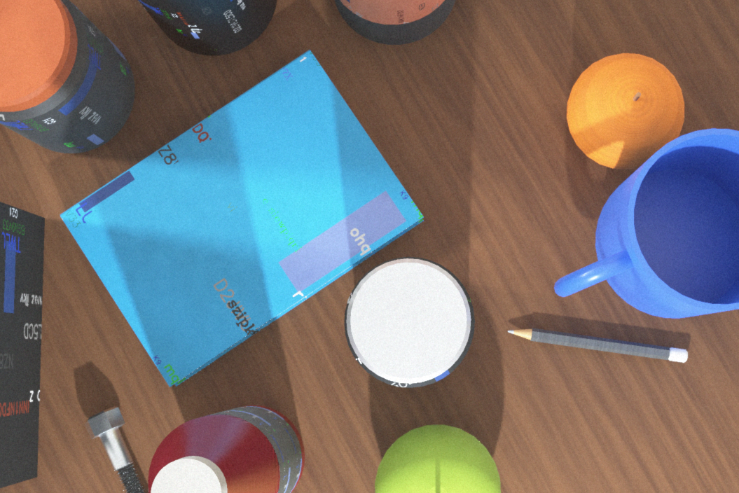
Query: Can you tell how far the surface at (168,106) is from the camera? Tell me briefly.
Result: The surface at (168,106) sits 654 millimetres from the camera.
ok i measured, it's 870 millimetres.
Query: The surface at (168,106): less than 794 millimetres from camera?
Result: no
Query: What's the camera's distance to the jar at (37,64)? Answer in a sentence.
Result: Measured from the camera, the jar at (37,64) is 719 millimetres away.
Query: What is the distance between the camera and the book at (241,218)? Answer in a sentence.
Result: In camera coordinates, the book at (241,218) has a depth of 835 millimetres.
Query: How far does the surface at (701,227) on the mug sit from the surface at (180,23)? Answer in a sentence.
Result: Measured in 3D, the distance from the surface at (701,227) on the mug to the surface at (180,23) is 421 millimetres.
